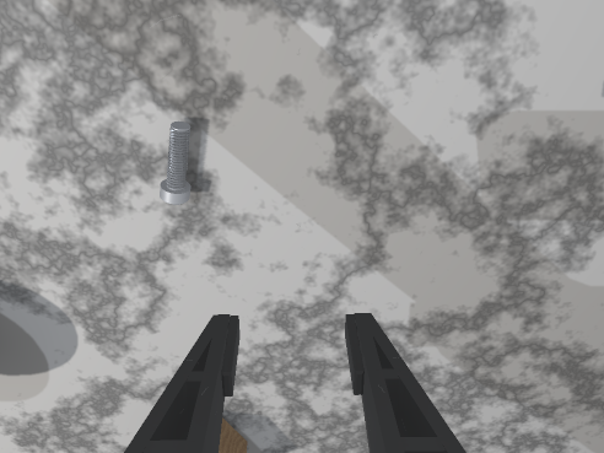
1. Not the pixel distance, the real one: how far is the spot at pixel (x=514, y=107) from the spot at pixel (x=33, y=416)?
roughly 30.3 cm
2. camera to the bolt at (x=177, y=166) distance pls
23 cm.
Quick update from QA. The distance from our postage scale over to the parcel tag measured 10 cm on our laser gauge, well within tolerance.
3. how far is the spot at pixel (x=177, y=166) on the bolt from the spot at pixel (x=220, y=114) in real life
They're about 2.7 cm apart.
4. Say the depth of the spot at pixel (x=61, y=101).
Roughly 22.4 cm.
